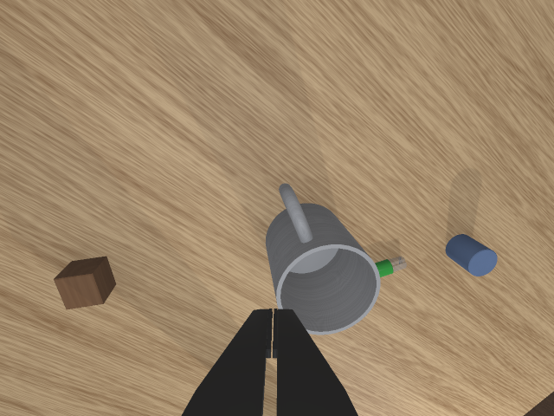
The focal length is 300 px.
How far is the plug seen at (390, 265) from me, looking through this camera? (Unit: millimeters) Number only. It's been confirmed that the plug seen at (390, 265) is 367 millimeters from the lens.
367
